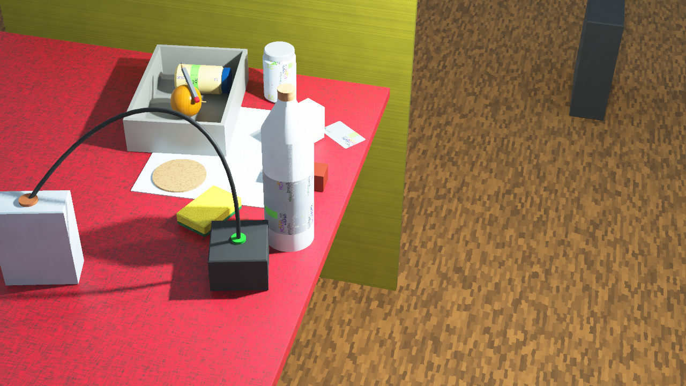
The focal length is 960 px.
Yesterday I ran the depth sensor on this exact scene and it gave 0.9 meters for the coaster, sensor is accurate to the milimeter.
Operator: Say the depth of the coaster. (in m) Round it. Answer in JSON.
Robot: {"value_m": 0.9}
